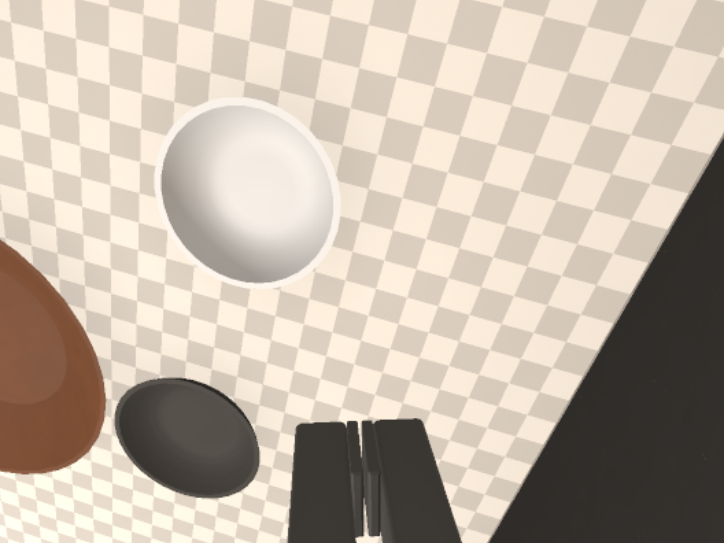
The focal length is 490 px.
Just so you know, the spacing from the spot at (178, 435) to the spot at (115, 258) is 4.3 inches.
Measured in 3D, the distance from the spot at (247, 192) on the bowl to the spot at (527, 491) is 40.7 inches.
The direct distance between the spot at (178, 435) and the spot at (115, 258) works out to 4.3 inches.
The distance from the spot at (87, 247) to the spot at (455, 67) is 7.4 inches.
